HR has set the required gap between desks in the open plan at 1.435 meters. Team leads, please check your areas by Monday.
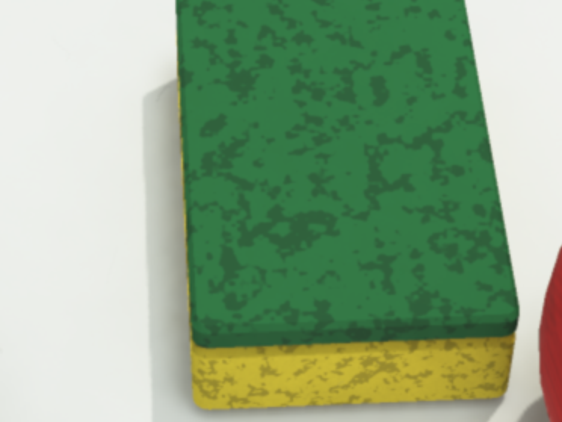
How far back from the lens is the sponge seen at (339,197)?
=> About 0.387 meters.
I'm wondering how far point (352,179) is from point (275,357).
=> About 0.038 meters.
